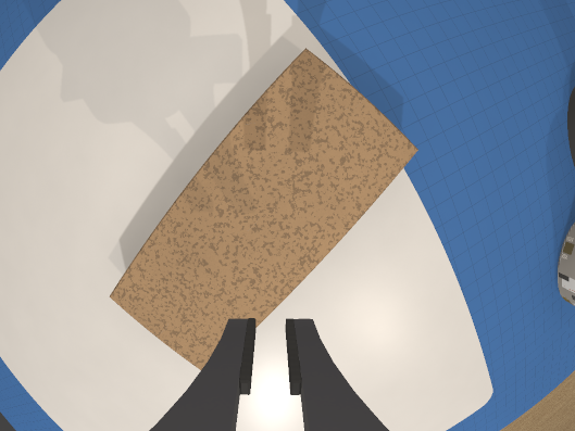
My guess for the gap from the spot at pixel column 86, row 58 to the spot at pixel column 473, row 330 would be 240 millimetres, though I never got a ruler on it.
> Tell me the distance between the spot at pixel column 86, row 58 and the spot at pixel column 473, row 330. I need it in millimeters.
299
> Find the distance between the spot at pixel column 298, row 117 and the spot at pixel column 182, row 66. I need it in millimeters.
72
